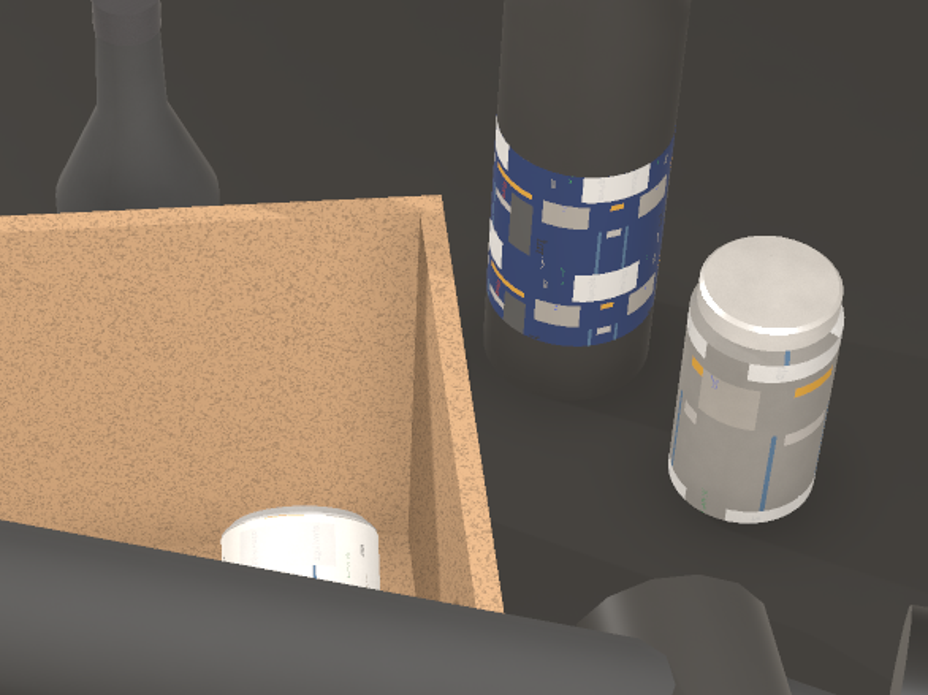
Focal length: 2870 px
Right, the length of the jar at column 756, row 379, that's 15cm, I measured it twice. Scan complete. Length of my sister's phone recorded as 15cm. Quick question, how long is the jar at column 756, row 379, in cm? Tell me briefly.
No need to estimate: it's 15cm.

